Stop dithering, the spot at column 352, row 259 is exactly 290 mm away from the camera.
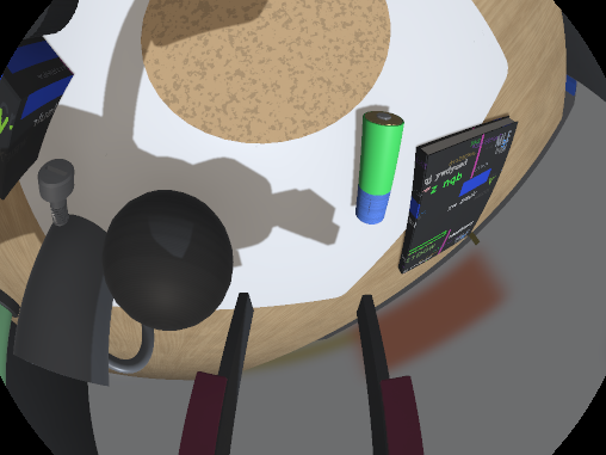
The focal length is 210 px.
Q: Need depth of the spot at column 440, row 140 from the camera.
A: The camera is 164 mm from the spot at column 440, row 140.
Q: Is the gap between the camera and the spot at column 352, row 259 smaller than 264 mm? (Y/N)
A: N.
